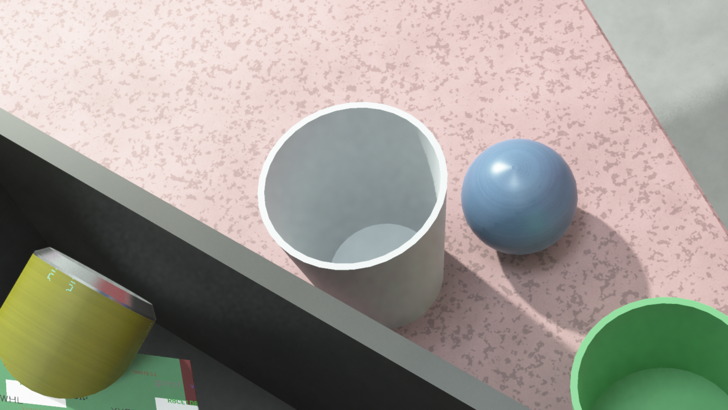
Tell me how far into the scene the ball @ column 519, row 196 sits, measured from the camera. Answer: The camera is 681 mm from the ball @ column 519, row 196.
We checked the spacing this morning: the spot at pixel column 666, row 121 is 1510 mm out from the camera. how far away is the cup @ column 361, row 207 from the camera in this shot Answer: 731 mm.
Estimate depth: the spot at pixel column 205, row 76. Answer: Depth: 812 mm.
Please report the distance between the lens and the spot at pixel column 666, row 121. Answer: The depth is 1510 mm.
